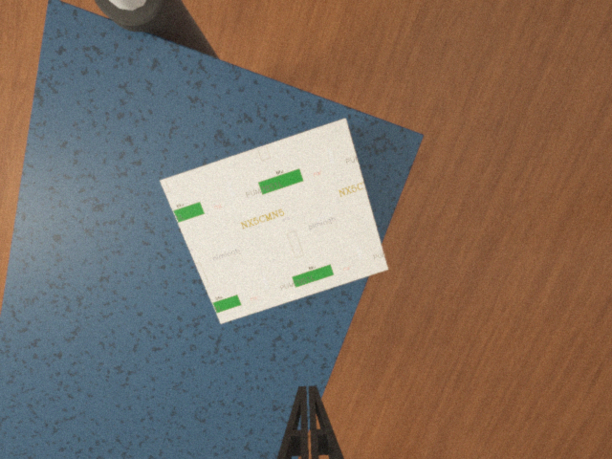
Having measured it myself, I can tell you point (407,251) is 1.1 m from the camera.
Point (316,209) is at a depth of 0.36 m.
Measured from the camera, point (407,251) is 1.1 m away.
